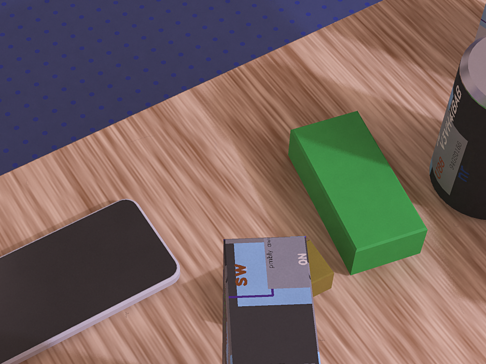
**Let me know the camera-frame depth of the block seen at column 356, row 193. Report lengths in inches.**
24.6

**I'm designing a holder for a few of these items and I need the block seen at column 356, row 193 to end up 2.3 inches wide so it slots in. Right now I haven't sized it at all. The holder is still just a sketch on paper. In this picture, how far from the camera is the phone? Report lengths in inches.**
24.1

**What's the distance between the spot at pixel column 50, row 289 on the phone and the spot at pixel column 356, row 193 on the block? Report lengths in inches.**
8.1

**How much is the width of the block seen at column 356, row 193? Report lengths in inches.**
2.2

